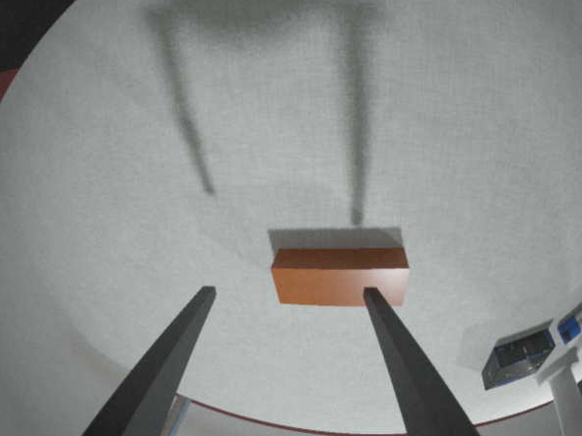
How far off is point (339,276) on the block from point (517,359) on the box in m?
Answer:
0.236 m.
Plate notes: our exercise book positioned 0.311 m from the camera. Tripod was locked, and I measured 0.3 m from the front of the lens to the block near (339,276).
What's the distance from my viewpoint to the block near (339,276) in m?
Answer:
0.3 m.
